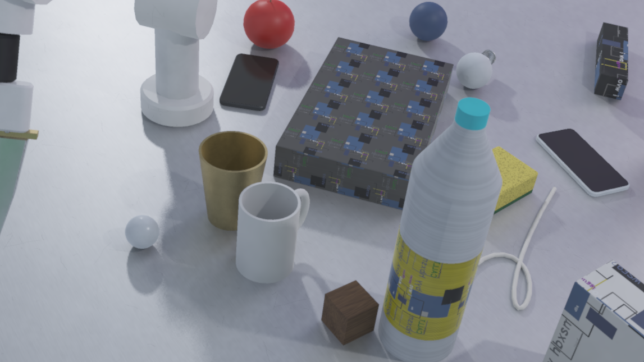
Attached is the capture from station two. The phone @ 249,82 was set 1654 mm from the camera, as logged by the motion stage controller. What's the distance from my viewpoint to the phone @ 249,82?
1654 mm
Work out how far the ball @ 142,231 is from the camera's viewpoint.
About 1260 mm
